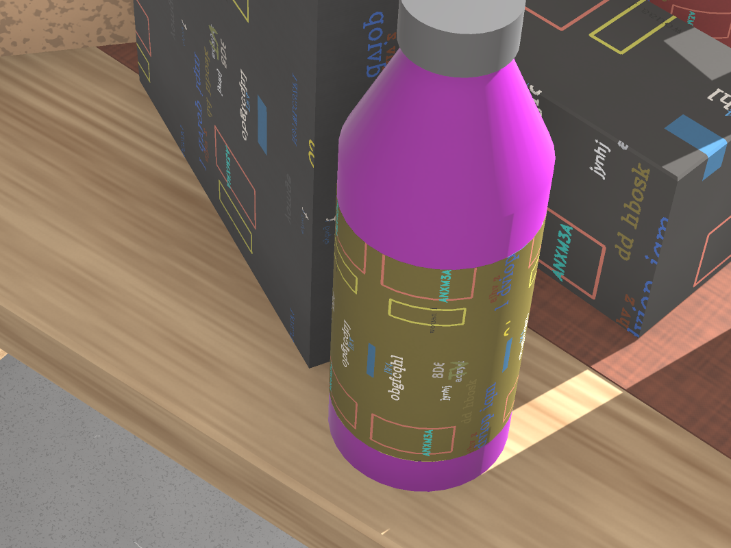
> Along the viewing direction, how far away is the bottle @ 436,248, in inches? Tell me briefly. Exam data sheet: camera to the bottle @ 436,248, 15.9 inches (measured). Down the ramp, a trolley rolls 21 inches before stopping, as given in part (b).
It's 15.9 inches away.
